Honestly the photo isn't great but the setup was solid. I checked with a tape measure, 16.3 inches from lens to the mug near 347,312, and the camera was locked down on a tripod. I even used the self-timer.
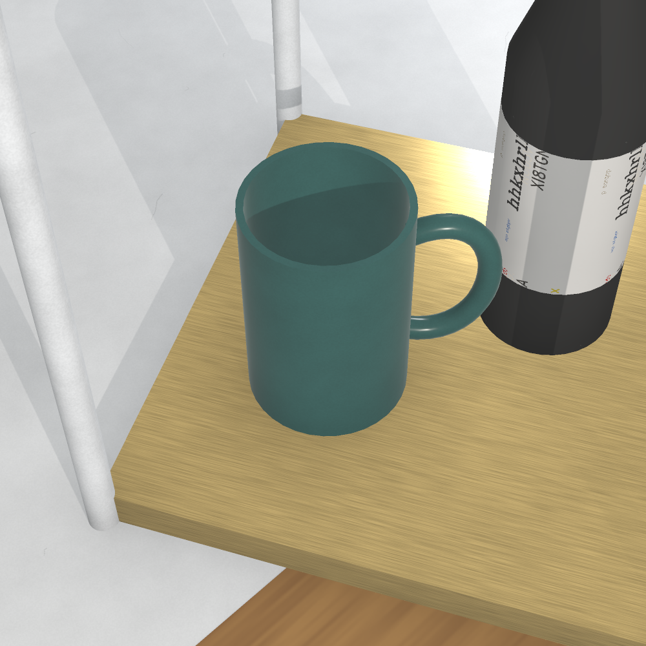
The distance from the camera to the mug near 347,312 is 16.3 inches.
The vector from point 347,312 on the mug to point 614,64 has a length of 4.3 inches.
